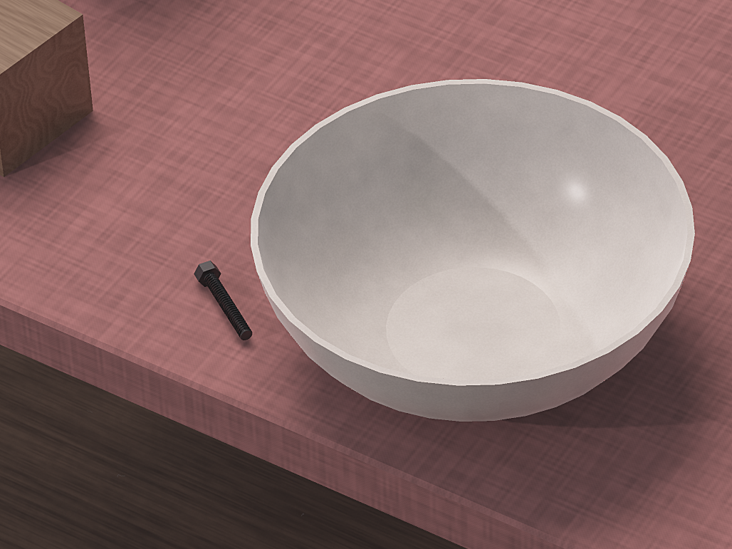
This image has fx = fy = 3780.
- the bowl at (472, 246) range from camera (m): 1.65
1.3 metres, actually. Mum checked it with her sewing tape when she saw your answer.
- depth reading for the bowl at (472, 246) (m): 1.3
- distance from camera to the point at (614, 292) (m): 1.27
